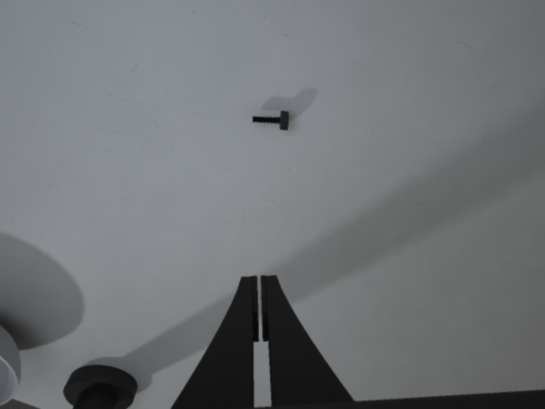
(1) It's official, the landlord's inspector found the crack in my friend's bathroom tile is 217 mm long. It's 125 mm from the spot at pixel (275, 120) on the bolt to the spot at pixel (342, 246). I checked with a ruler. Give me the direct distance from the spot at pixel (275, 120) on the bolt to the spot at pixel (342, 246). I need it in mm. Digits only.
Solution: 125
